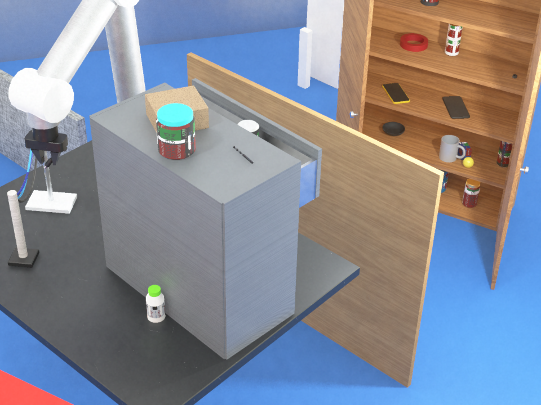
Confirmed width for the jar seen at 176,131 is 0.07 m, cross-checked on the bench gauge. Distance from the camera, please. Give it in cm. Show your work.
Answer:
True size = 7.0 cm (as stated)
Edge pixels: (157, 132), (194, 130)
Apparent size = sqrt((194 - 157)^2 + (132 - 130)^2) = 37 px
Focal length: about 950 px
Depth = focal length * true size / apparent size = 950 * 7.0 / 37 = 179.7 cm
